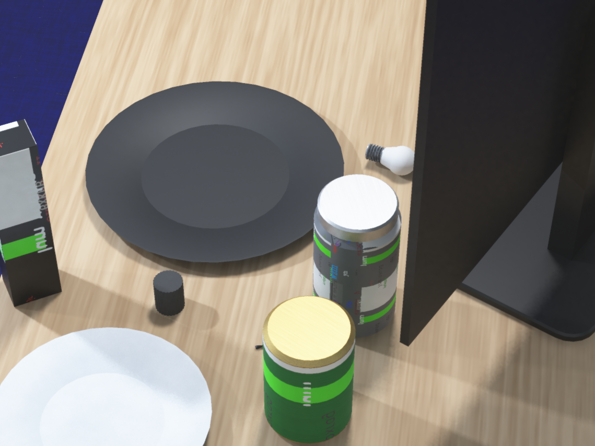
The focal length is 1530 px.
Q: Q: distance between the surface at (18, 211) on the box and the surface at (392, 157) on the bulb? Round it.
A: 38 cm.
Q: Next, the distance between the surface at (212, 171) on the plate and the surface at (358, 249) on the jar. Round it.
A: 27 cm.
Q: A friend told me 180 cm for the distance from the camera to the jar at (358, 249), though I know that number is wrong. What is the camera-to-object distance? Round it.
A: 126 cm.
